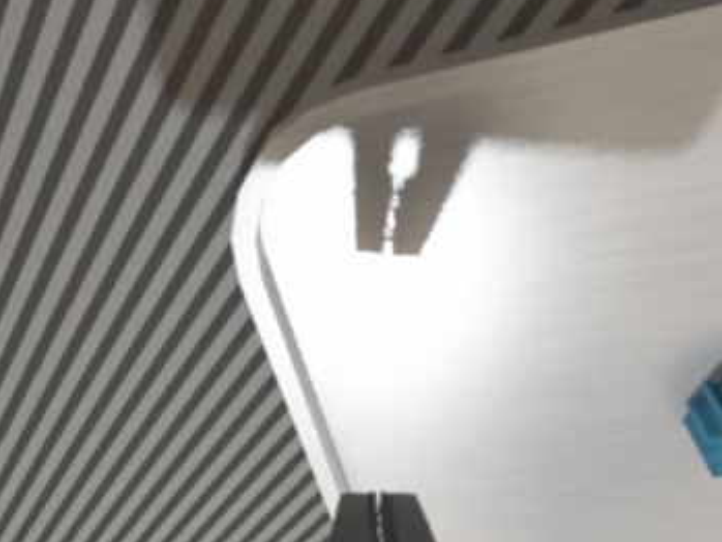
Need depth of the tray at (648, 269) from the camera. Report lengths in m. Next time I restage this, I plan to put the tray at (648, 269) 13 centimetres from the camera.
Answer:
about 0.167 meters
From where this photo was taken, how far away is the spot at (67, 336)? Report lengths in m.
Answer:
about 0.188 meters
